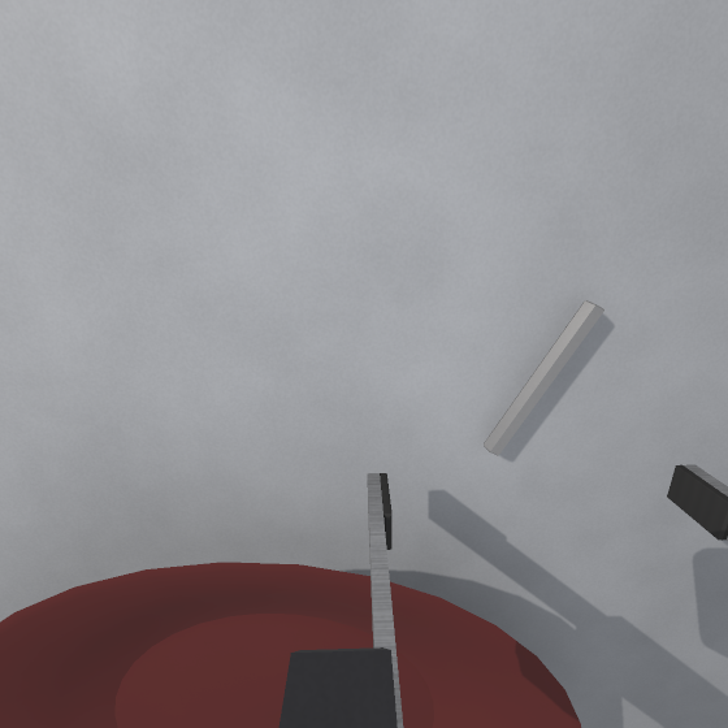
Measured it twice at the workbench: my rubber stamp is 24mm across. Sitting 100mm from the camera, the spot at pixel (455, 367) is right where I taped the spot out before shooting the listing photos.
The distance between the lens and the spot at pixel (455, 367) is 100mm.
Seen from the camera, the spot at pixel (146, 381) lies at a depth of 99mm.
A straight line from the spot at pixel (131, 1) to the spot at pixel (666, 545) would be 199mm long.
